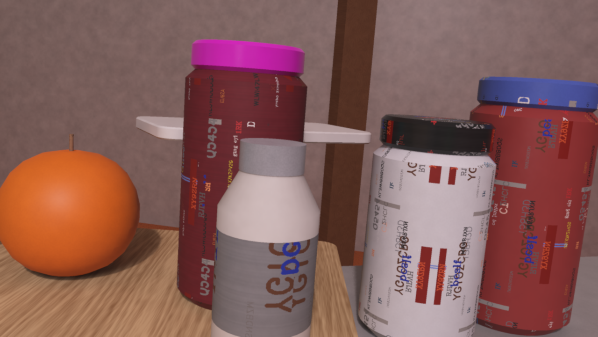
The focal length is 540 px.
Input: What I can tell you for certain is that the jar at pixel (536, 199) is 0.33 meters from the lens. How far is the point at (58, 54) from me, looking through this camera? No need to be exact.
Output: Depth: 3.64 meters.
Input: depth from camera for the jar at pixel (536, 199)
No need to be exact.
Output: 0.33 meters.
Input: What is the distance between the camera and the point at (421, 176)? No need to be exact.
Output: The camera is 0.3 meters from the point at (421, 176).
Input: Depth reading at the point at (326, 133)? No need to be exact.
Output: That's 0.45 meters.
